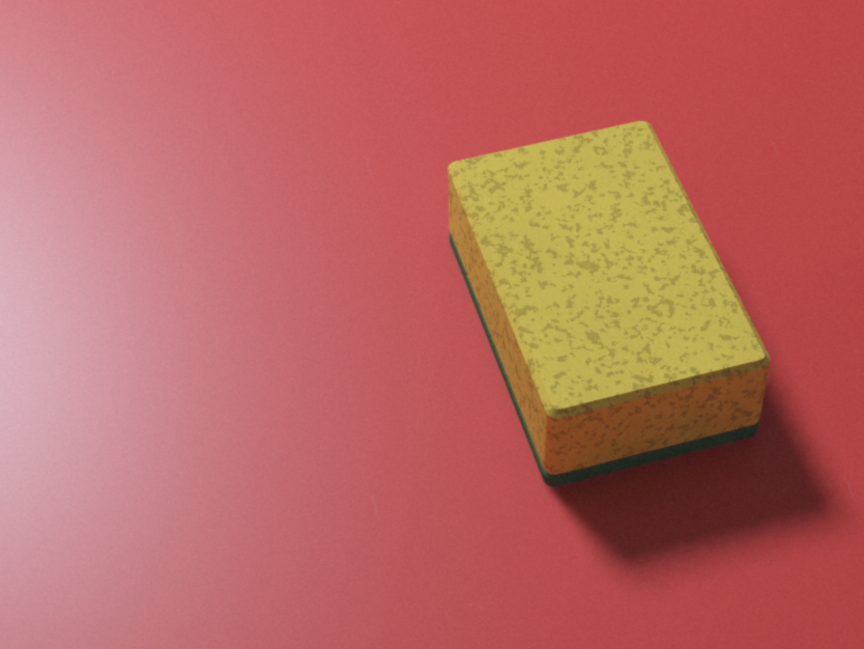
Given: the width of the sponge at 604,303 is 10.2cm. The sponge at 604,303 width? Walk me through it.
Physical span = 10.2 cm (as stated)
Answer: 10.2 cm
